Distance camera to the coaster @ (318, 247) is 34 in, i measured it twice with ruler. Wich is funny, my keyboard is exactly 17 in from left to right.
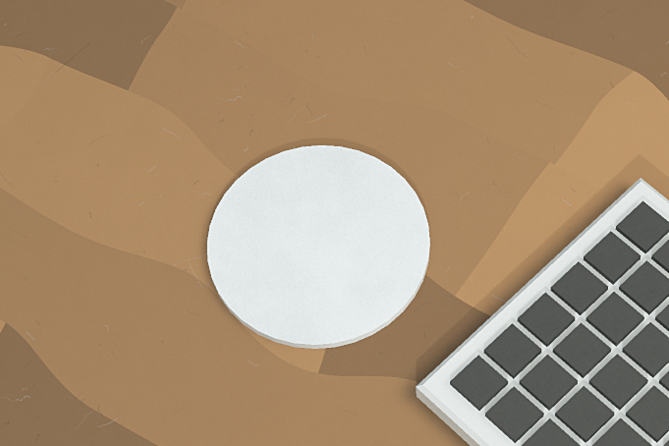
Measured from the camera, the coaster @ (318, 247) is 34 in away.
